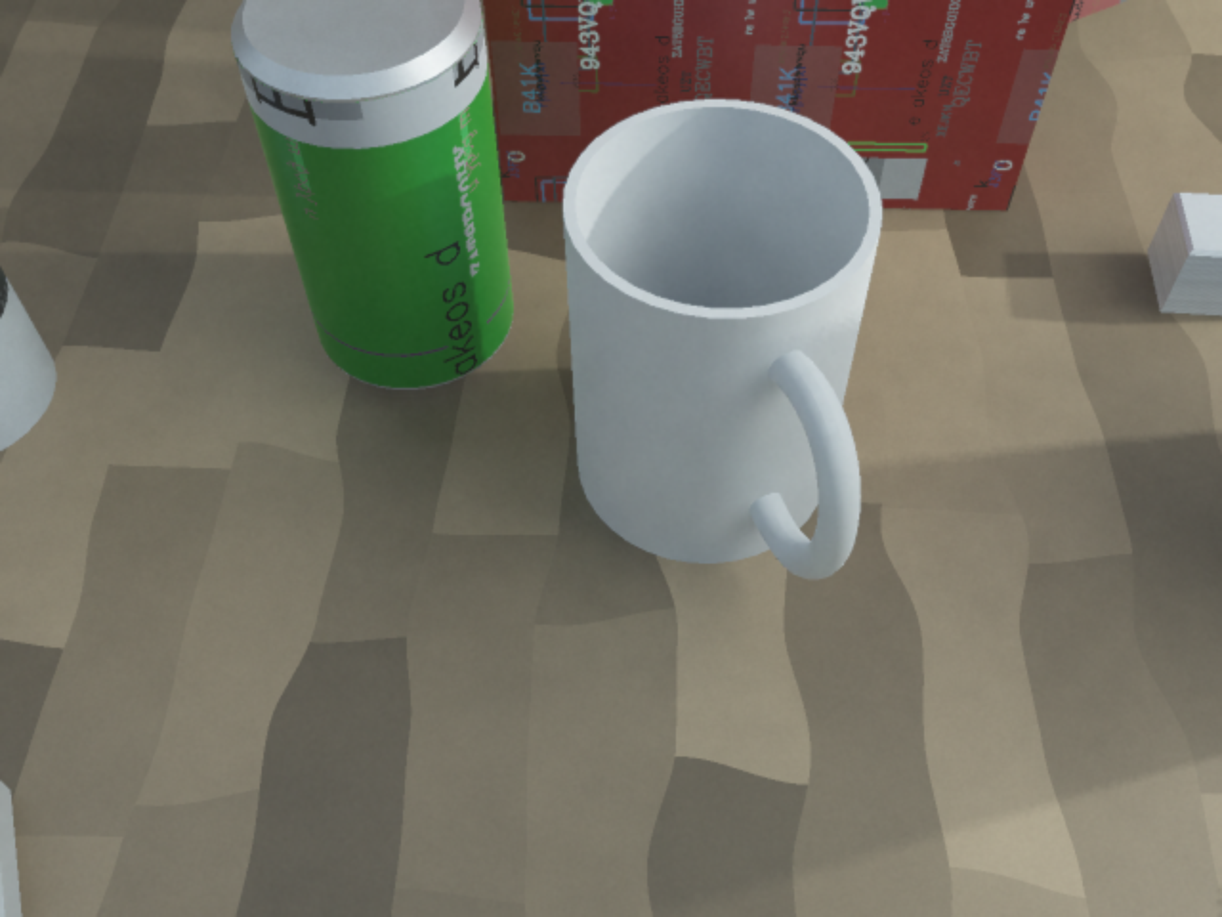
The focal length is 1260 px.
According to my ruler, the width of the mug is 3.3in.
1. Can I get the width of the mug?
3.3in
